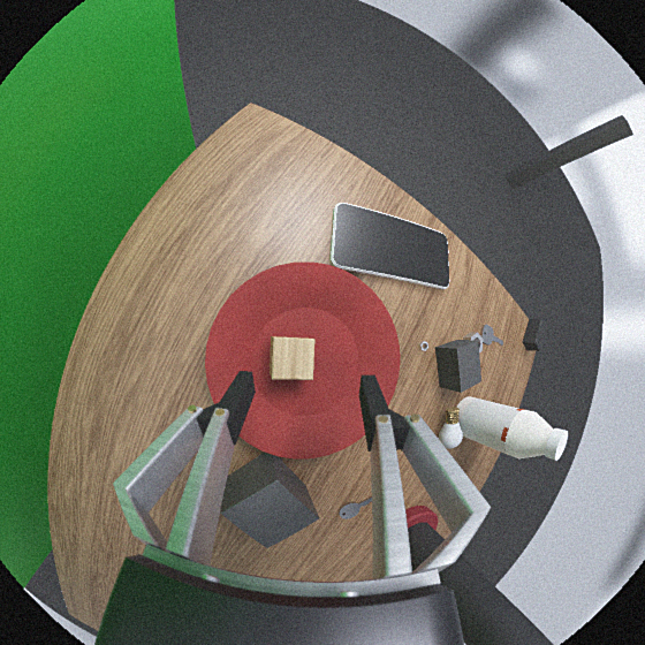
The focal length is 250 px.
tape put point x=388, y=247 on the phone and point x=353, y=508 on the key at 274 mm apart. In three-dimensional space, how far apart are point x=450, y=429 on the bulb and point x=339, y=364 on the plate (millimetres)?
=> It comes to 148 mm.
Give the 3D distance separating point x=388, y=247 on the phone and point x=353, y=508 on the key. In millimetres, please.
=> I'll go with the given 274 mm.
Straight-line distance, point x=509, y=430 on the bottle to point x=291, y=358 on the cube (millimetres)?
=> 215 mm
